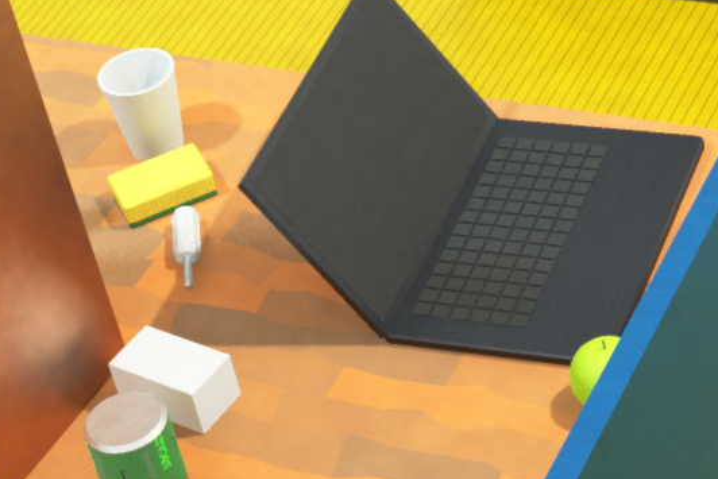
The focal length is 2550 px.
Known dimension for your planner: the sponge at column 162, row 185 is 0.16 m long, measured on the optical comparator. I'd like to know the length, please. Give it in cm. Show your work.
Real span ≈ 16.0 cm (your figure)
So the length is 16.0 cm.
